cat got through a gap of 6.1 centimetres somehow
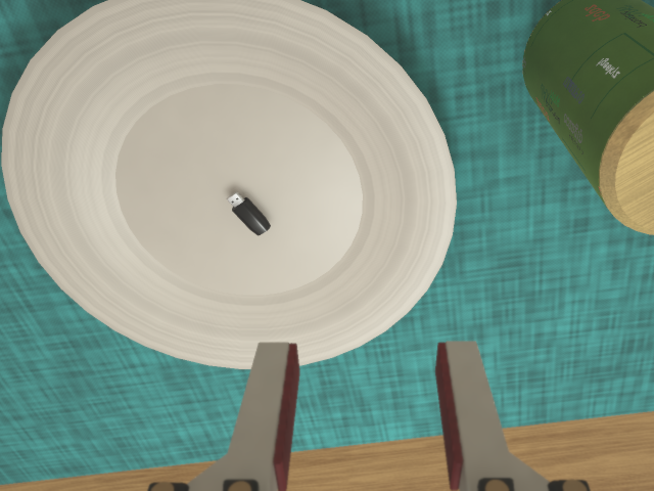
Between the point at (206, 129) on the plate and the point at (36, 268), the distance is 15.8 centimetres.
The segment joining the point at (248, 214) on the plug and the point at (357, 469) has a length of 150.5 centimetres.
